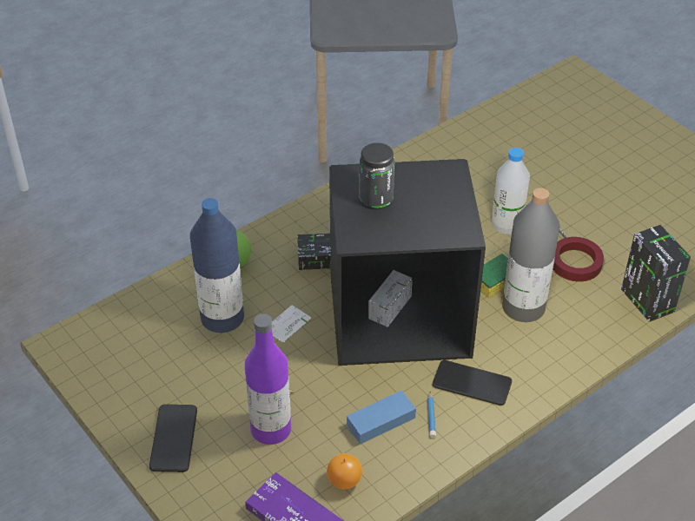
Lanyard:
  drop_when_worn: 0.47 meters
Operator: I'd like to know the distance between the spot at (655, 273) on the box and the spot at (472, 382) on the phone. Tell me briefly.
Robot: Estimated: 0.42 meters.
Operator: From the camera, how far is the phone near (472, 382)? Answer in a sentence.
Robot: It's about 2.31 meters away.
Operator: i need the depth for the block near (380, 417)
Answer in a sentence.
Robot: The block near (380, 417) sits about 2.23 meters away.
